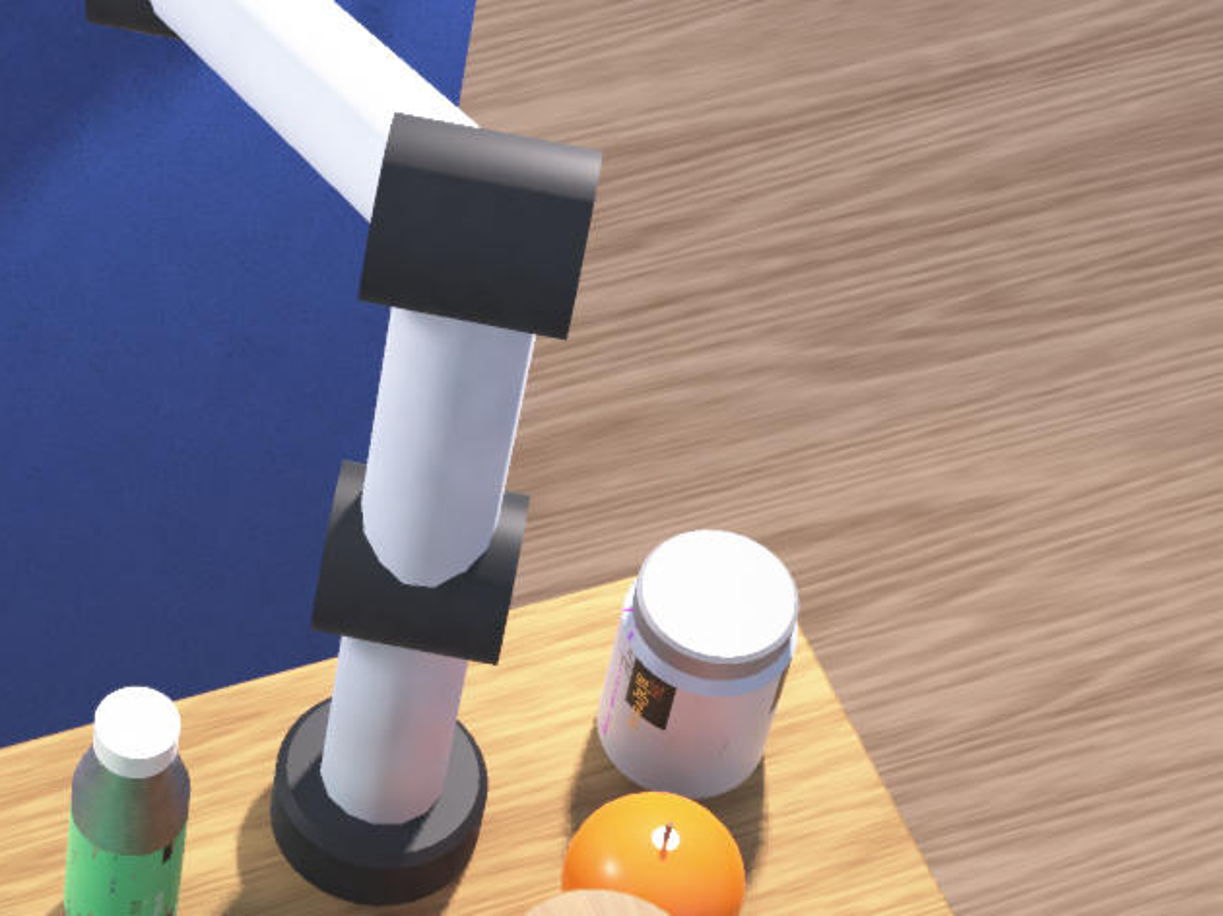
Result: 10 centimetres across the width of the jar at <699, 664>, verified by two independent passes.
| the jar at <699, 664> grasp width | 10 centimetres |
